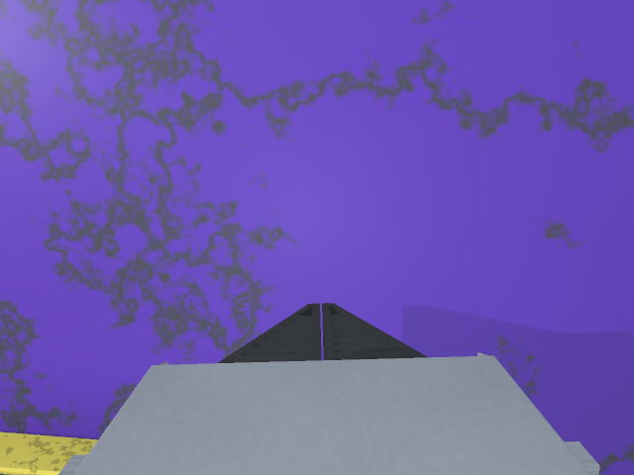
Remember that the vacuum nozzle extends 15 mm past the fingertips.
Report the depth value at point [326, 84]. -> 131 mm
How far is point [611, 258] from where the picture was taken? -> 149 mm
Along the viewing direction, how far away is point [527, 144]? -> 137 mm
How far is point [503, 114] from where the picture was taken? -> 134 mm
